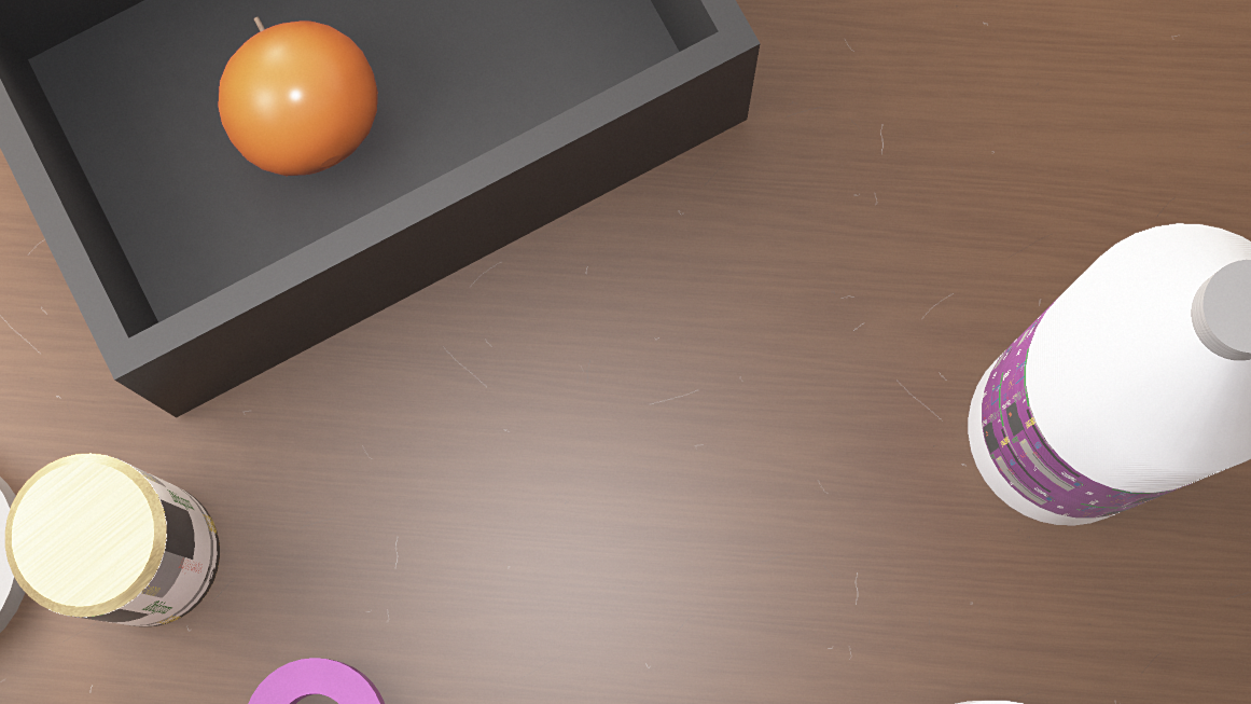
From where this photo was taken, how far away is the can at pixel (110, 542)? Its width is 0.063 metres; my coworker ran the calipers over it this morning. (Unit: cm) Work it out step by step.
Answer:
Actual span ≈ 6.3 cm (your figure)
Endpoints: (100, 619), (125, 463)
Span in pixels = √((125 - 100)² + (619 - 463)²) = 158 px
Focal length ≈ 2190 px
Distance = focal length × actual span / span in pixels = 2190 × 6.3 / 158 = 87.3 cm
